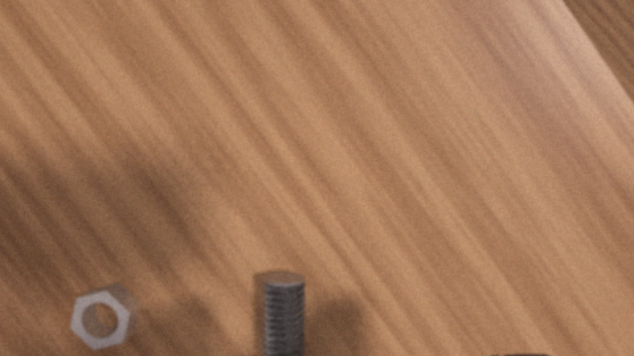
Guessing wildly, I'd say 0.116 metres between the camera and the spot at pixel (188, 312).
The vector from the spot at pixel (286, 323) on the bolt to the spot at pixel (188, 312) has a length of 0.036 metres.
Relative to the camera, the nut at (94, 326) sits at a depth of 0.184 metres.
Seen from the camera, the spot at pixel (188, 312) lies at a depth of 0.184 metres.
